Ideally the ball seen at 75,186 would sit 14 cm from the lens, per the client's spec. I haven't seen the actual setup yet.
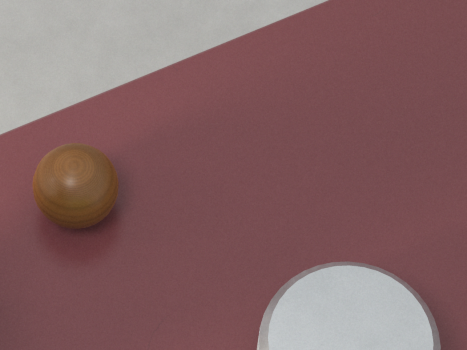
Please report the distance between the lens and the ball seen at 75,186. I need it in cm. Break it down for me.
True size ≈ 4.2 cm
Edge pixels: (33, 191), (118, 179)
Size in the image = √((118 - 33)² + (191 - 179)²) = 86 px
Focal length ≈ 1670 px
Depth = focal length · true size / size in the image = 1670 · 4.2 / 86 = 81.6 cm
